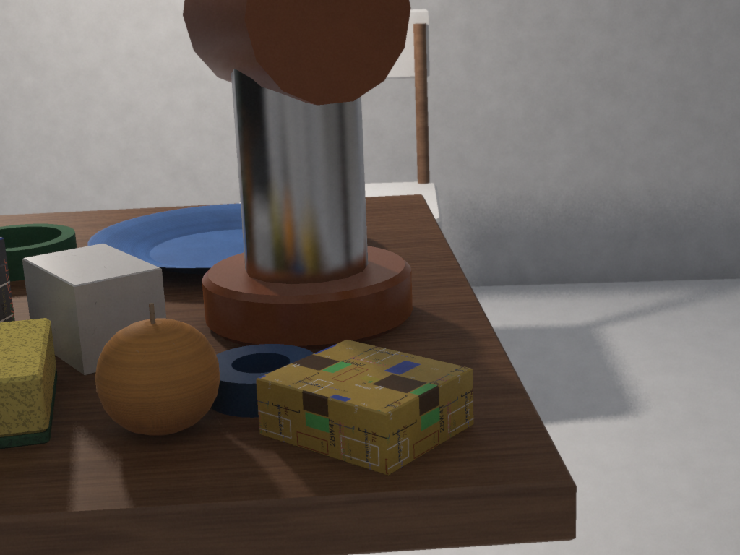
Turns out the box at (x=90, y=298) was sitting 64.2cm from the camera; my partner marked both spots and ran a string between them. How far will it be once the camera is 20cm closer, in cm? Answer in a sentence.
Going by the figure you gave, it's 44.2cm.
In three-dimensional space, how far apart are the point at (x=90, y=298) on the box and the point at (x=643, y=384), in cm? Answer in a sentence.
The Euclidean distance from the point at (x=90, y=298) on the box to the point at (x=643, y=384) measures 206.9cm.
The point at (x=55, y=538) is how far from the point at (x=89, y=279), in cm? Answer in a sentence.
The distance from the point at (x=89, y=279) to the point at (x=55, y=538) is 19.7cm.
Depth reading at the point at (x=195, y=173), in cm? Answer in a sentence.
Seen from the camera, the point at (x=195, y=173) lies at a depth of 328cm.
